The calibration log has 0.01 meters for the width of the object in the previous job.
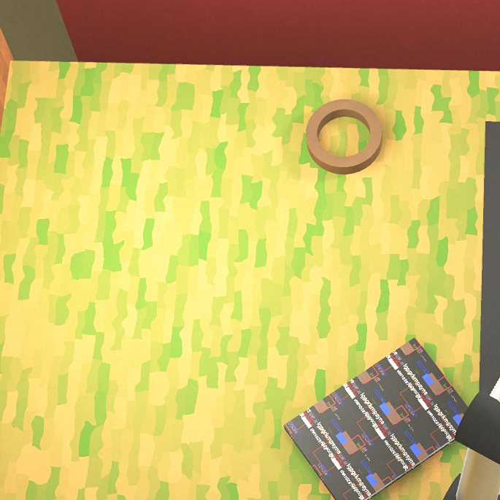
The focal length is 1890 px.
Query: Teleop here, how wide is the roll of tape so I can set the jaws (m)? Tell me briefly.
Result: It's about 0.11 meters across.
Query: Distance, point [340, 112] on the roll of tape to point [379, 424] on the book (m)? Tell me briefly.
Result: 0.47 meters or so.
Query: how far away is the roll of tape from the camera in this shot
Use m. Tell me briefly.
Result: Maybe 2.72 meters.
